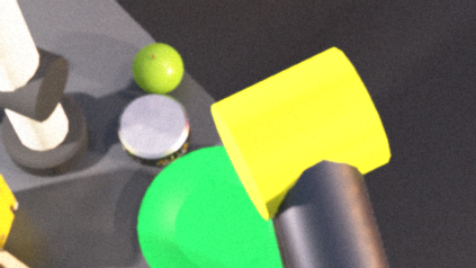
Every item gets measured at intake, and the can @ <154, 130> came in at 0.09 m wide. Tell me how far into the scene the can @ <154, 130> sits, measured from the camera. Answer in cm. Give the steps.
Real size ≈ 9.0 cm (given)
Endpoints: (118, 130), (190, 130)
Size in pixels = 190 - 118 = 72 px
Focal length ≈ 1680 px
Distance from the camera = focal length × real size / size in pixels = 1680 × 9.0 / 72 = 210.0 cm
